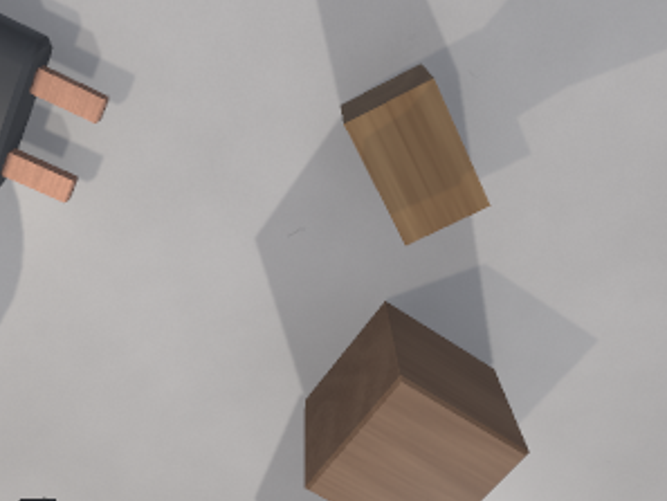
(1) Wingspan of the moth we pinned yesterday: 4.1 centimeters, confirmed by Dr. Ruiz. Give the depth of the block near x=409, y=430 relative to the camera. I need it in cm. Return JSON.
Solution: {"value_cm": 17.5}
